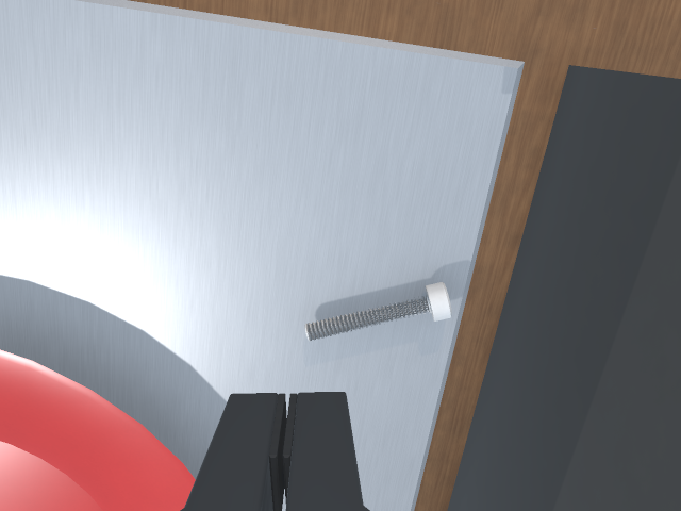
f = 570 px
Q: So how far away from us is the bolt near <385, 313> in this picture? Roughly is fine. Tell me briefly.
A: It's about 18 cm away.
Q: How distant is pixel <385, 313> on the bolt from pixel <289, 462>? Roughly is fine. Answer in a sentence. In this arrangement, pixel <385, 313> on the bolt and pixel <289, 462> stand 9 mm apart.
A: It looks closer to 9 cm, so I'd double-check that 9 mm.
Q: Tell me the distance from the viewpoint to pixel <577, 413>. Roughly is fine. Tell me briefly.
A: Maybe 78 cm.
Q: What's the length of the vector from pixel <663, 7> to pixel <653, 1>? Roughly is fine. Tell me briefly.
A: Approximately 2 cm.
